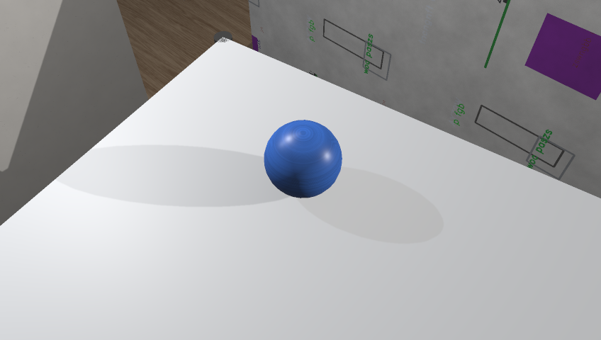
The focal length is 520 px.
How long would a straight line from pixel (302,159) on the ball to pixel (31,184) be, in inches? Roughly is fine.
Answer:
46 inches
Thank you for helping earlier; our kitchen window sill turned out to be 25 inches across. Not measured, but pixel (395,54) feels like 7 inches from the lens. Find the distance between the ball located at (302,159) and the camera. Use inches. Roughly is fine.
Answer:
10 inches
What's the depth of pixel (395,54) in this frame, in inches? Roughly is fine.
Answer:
34 inches
